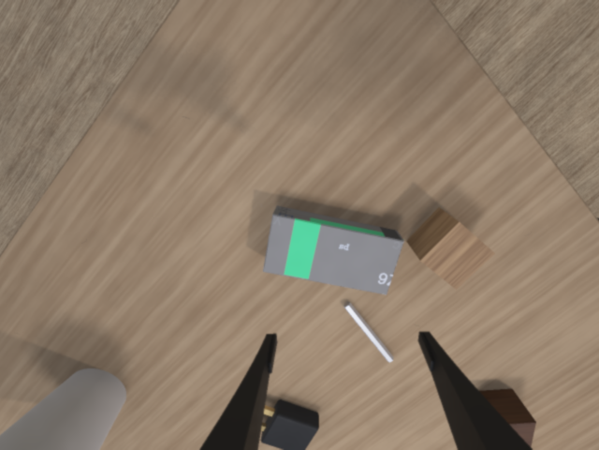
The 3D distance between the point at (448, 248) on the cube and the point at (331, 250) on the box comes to 8.3 centimetres.
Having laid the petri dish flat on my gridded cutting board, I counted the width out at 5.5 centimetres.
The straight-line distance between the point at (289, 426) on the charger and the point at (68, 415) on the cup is 18.2 centimetres.
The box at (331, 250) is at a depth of 22.8 centimetres.
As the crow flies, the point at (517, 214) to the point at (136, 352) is 35.8 centimetres.
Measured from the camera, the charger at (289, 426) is 29.6 centimetres away.
